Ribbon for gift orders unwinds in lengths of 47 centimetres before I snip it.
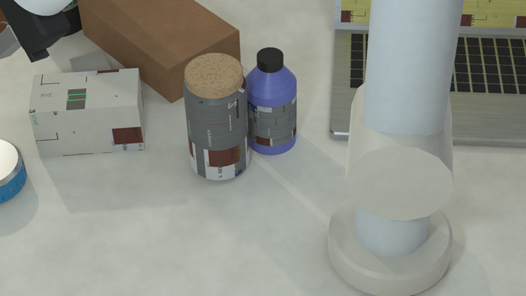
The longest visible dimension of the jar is 15 centimetres.
